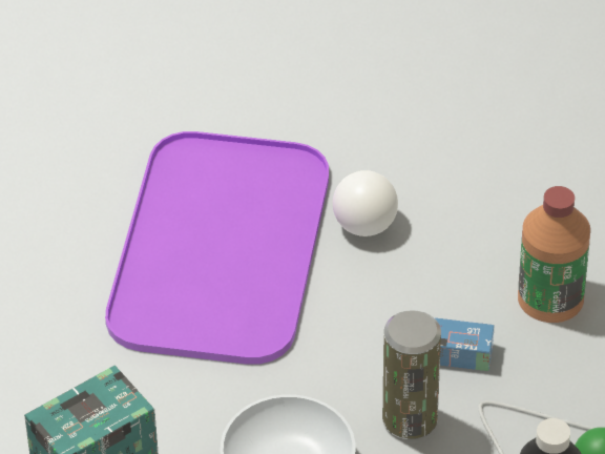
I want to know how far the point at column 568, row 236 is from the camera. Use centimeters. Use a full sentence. Seen from the camera, the point at column 568, row 236 lies at a depth of 261 cm.
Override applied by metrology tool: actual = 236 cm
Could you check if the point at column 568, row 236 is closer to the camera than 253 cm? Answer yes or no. yes
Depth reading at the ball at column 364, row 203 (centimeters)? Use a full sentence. The scene depth at the ball at column 364, row 203 is 246 cm.
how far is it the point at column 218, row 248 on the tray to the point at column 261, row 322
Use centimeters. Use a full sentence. Measured in 3D, the distance from the point at column 218, row 248 on the tray to the point at column 261, row 322 is 10 cm.
